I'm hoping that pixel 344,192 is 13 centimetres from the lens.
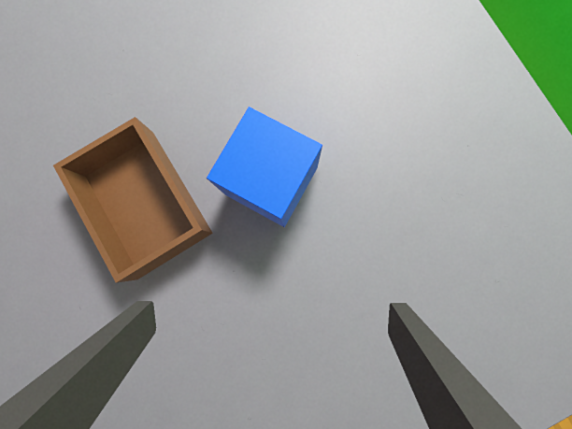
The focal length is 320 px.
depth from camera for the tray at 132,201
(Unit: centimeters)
26.9 centimetres

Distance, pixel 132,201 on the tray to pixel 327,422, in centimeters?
23.8 centimetres

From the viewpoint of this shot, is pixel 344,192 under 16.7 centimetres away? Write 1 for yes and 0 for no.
0

